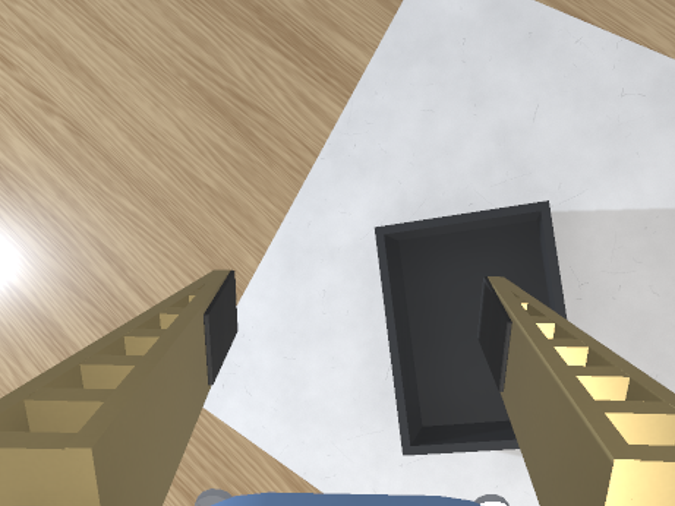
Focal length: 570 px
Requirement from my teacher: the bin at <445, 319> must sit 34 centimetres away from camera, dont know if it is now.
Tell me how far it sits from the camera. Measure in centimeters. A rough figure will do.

46

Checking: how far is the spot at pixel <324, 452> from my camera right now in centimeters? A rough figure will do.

48

